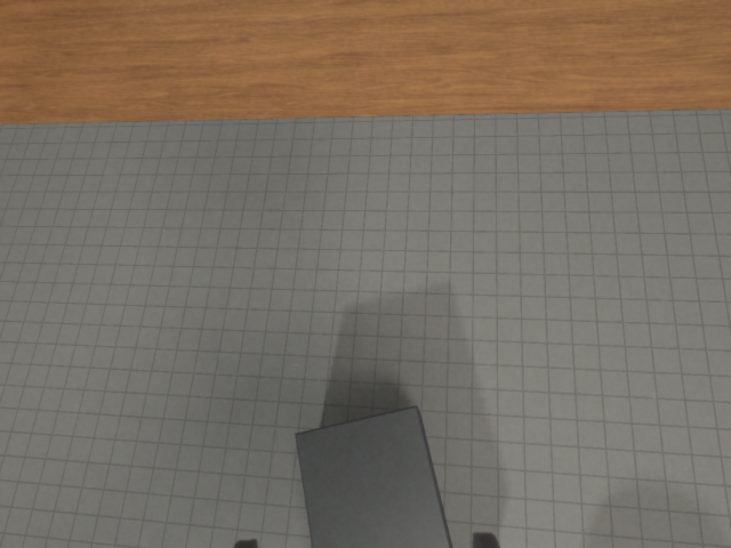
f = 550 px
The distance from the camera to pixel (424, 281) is 29.1 centimetres.
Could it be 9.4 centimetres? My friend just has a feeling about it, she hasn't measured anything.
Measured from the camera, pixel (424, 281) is 29.1 centimetres away.
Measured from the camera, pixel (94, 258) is 32.5 centimetres away.
